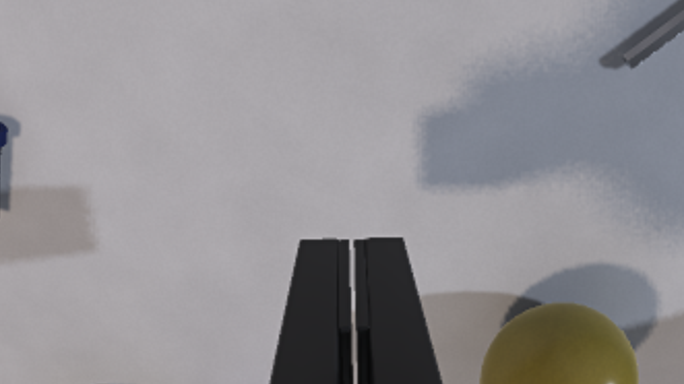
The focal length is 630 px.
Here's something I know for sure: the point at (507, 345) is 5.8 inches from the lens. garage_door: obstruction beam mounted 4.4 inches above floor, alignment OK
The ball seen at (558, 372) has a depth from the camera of 5.3 inches.
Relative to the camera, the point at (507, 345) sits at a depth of 5.8 inches.
